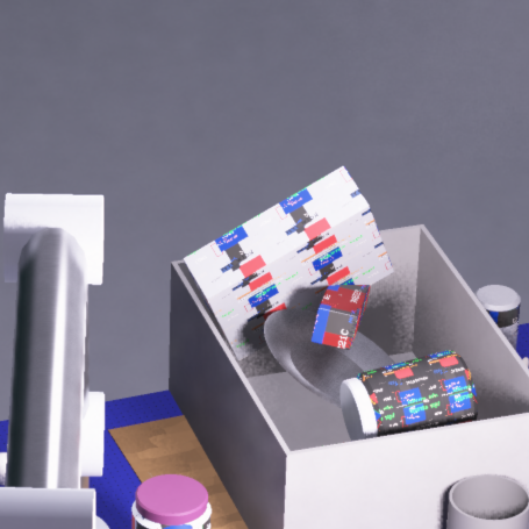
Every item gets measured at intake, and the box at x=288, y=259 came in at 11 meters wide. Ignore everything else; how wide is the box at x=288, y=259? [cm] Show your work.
11 meters can't be right, so I'll go by the picture.
Depth ≈ 373.5 cm
Edges: (209, 310), (373, 216)
Size in pixels = sqrt((373 - 209)^2 + (310 - 216)^2) = 189 px
Focal length ≈ 3480 px
Actual size = depth * size in pixels / focal length = 373.5 * 189 / 3480 = 20.3 cm
